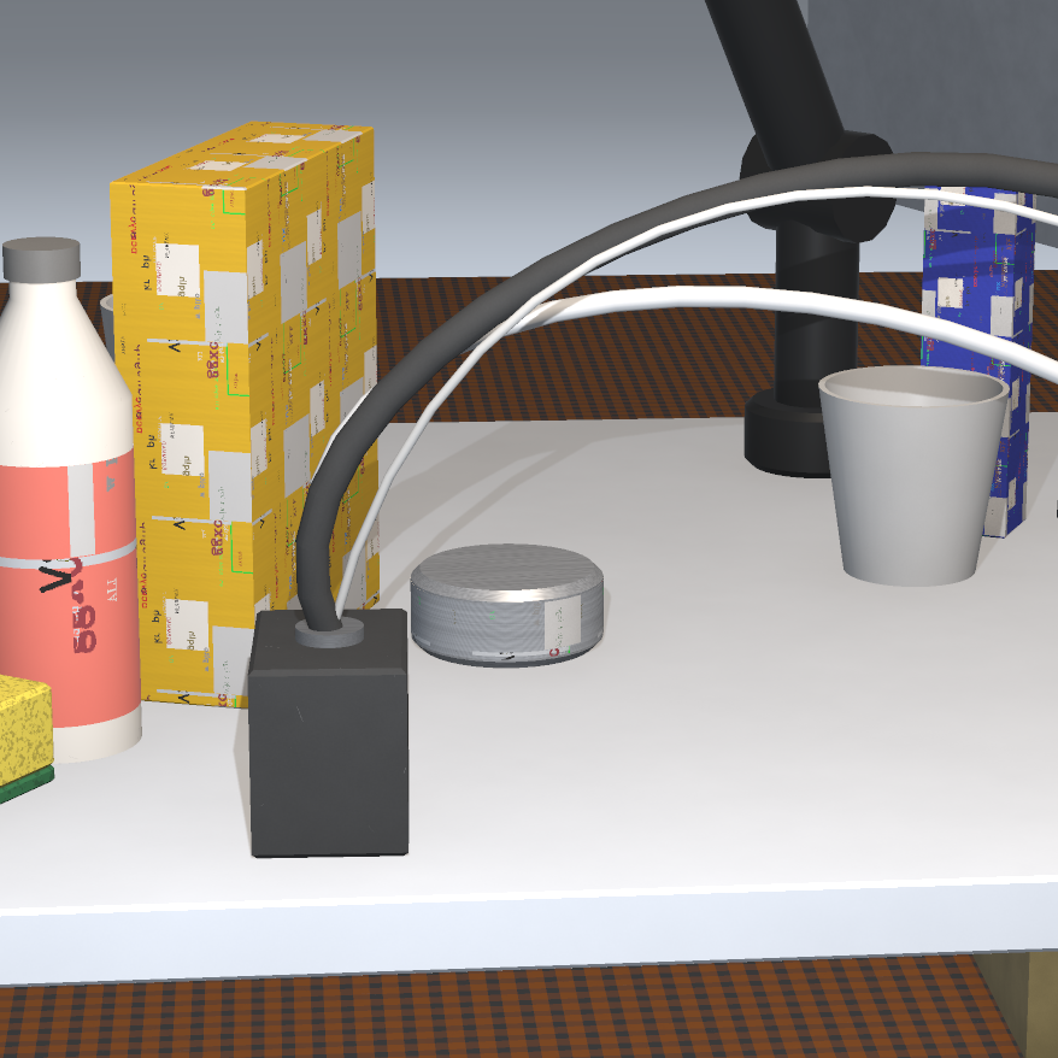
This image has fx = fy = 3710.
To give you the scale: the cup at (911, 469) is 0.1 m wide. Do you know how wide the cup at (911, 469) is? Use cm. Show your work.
Actual size = 10.0 cm (from the question)
No estimate is needed, so the answer is 10.0 cm.
